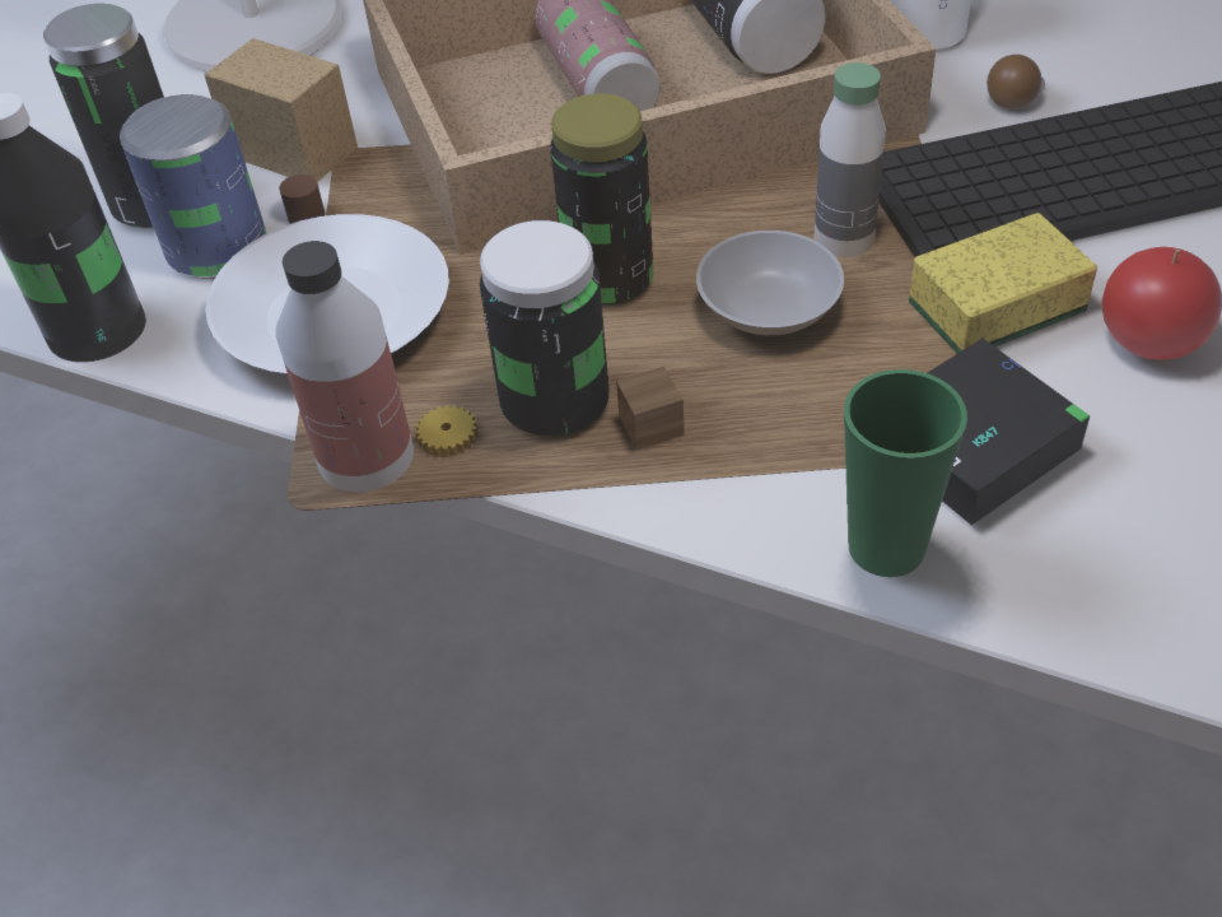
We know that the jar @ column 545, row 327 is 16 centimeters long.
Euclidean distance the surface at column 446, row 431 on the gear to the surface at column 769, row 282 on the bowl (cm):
30.4
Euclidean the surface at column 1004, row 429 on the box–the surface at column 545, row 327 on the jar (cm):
33.8
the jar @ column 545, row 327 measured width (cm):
8.2
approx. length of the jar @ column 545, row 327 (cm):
16
